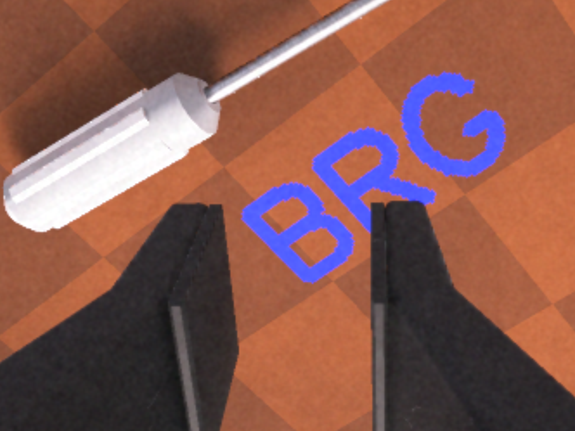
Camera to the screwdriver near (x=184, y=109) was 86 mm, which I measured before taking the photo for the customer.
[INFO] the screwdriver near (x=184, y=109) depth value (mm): 86
